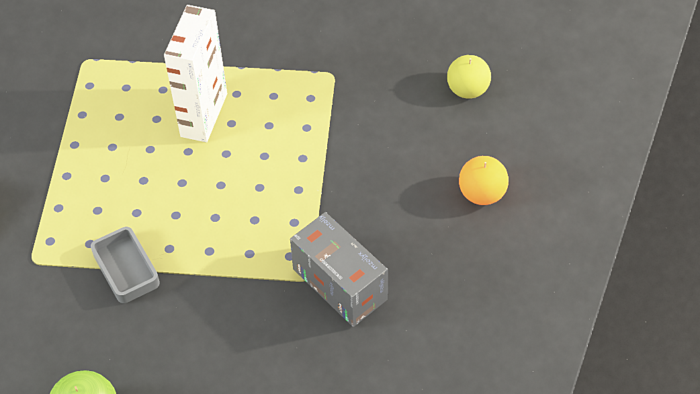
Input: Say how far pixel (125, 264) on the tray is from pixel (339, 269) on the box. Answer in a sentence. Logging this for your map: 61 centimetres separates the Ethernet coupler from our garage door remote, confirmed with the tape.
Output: The 3D distance between pixel (125, 264) on the tray and pixel (339, 269) on the box comes to 30 centimetres.
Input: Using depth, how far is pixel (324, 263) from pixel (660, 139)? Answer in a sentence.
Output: A string stretched from pixel (324, 263) to pixel (660, 139) would measure 144 centimetres.
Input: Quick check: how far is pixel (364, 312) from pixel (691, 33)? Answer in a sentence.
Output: The direct distance between pixel (364, 312) and pixel (691, 33) works out to 166 centimetres.
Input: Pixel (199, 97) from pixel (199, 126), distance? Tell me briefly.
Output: Between pixel (199, 97) and pixel (199, 126), the distance is 6 centimetres.
